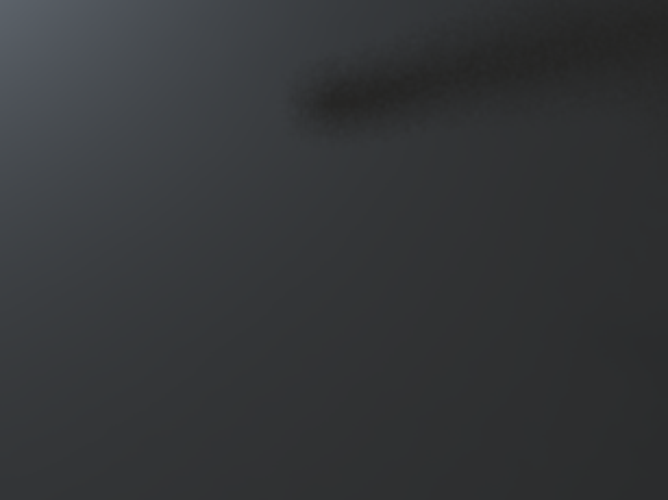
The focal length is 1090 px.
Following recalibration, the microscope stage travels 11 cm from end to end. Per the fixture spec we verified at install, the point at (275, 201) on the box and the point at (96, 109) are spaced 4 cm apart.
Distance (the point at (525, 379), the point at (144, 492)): 10 cm
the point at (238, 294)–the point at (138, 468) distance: 6 cm
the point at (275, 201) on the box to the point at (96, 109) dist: 4 cm
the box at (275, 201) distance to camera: 23 cm
